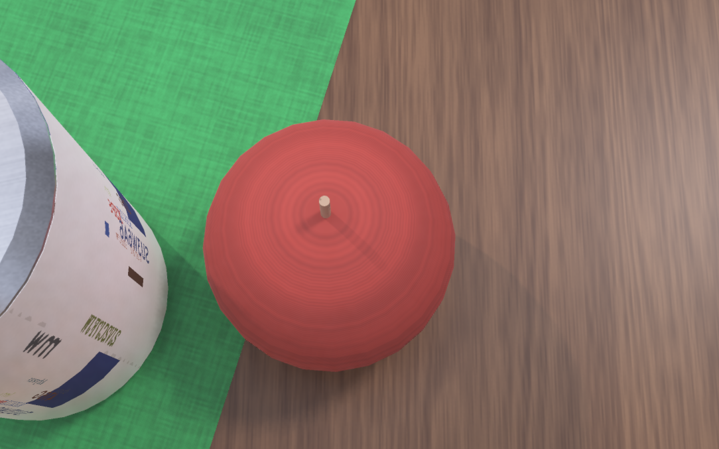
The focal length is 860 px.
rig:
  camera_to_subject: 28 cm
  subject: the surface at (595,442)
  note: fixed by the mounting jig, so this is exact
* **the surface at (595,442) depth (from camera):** 28 cm
